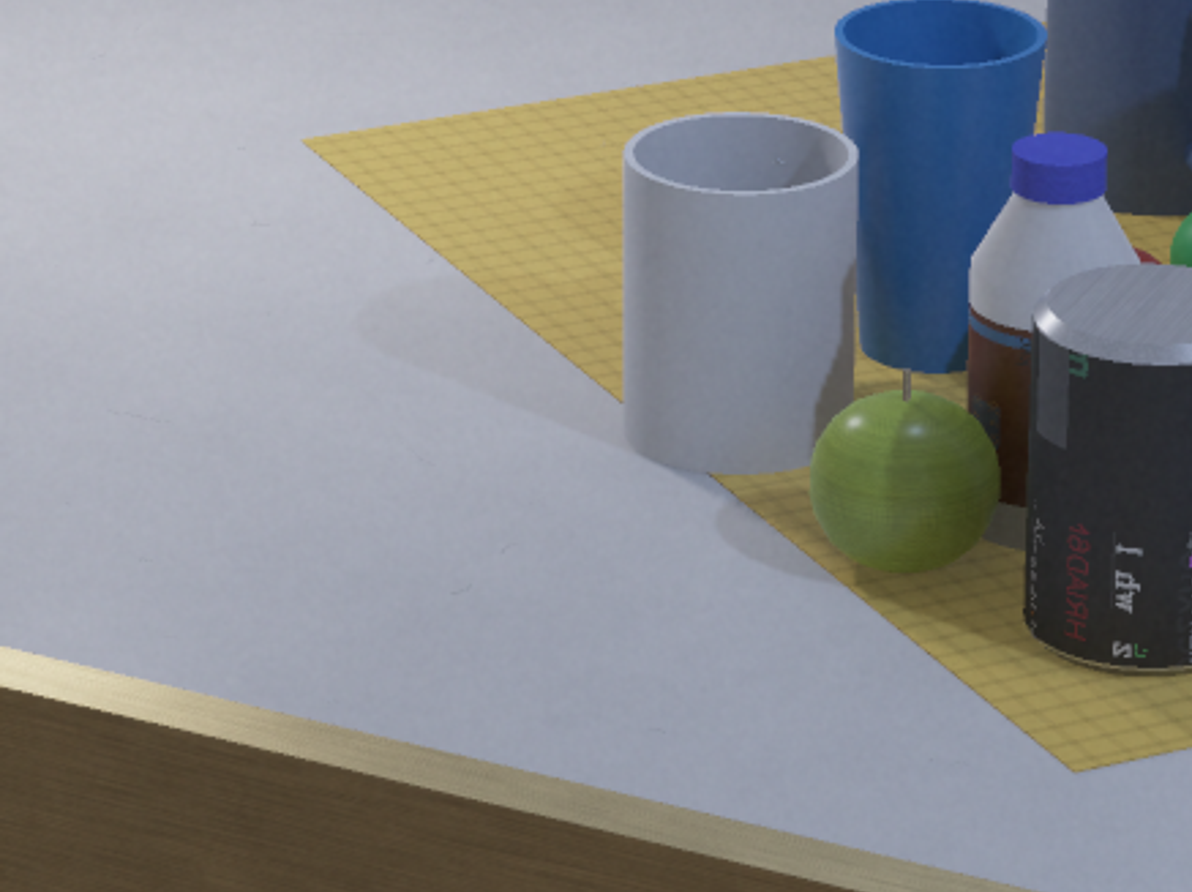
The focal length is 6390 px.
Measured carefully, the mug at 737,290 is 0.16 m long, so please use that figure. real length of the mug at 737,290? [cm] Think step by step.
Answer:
True size = 16.0 cm (given)
There's nothing to calculate: the length is 16.0 cm.
